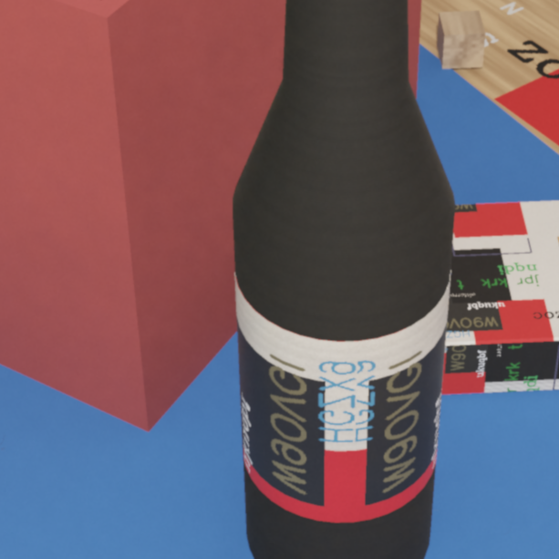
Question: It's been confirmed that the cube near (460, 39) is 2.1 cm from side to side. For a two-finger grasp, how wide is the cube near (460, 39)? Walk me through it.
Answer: Physical span = 2.1 cm, as given
So the width is 2.1 cm.
